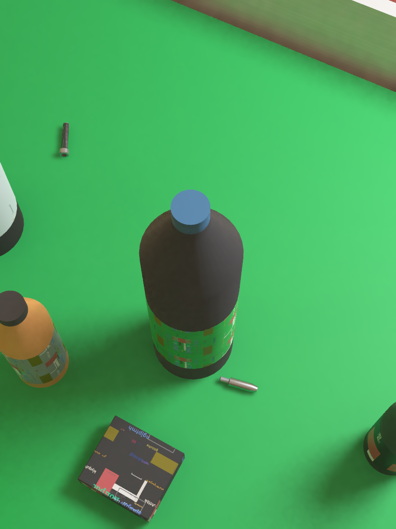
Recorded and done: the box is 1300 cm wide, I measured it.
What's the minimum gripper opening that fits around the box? It looks closer to 8.3 cm, so I'd double-check that 1300 cm.
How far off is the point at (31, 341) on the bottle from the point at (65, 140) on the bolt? About 32.2 cm.
